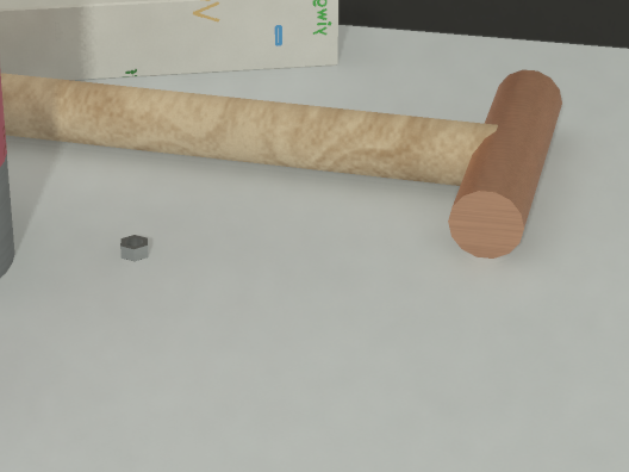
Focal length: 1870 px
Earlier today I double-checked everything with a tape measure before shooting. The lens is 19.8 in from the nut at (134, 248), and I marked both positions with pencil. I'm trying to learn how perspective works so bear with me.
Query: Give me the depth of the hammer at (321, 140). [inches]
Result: 21.3 in
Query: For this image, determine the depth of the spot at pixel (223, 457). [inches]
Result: 16.7 in
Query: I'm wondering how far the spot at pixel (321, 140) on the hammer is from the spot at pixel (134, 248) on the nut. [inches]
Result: 2.8 in
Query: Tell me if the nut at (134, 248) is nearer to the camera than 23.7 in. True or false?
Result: true
